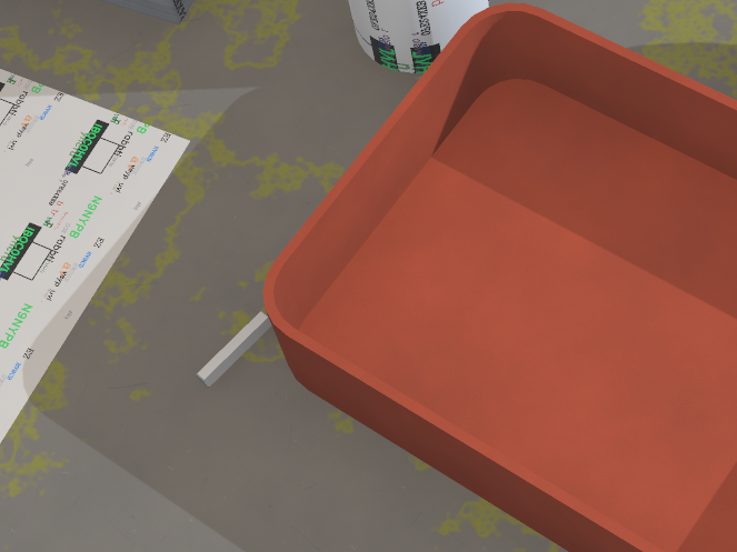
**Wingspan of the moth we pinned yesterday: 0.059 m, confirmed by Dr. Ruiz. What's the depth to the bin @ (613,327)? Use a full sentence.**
The depth of the bin @ (613,327) is 0.756 m.

